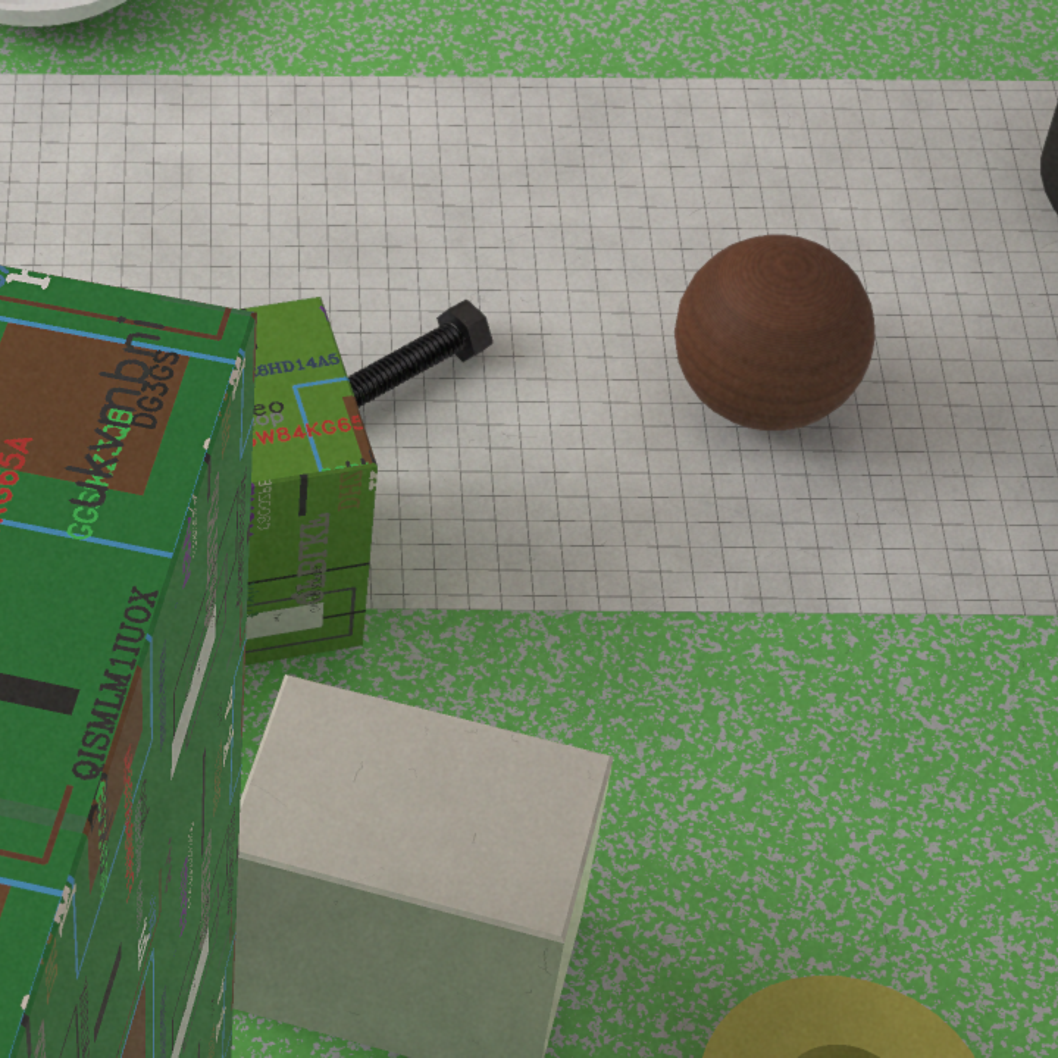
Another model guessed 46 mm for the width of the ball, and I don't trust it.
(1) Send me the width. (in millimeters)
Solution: 55 mm.
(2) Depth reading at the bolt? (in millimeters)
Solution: 889 mm.
